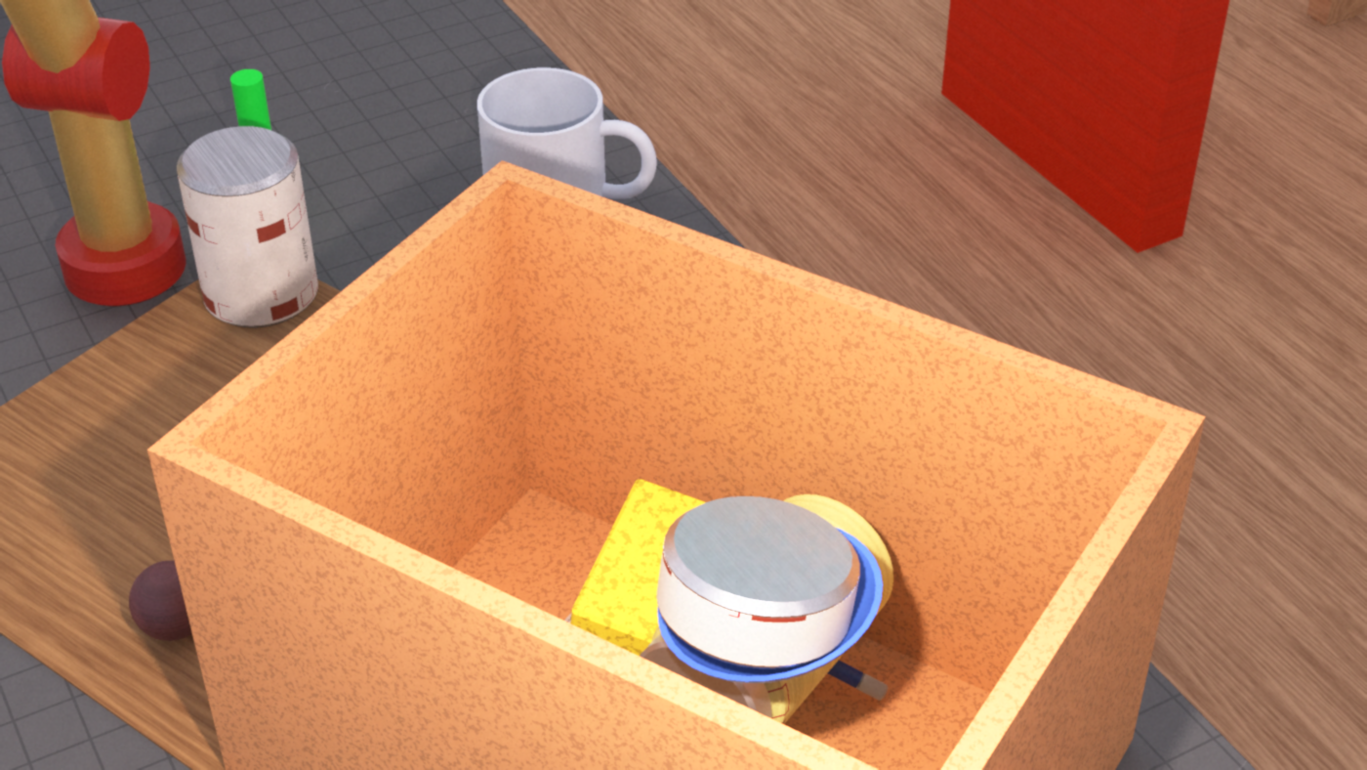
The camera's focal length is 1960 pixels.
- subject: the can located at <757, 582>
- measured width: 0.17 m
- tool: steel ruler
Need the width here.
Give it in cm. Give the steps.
Real size = 17.0 cm (from the question)
So the width is 17.0 cm.
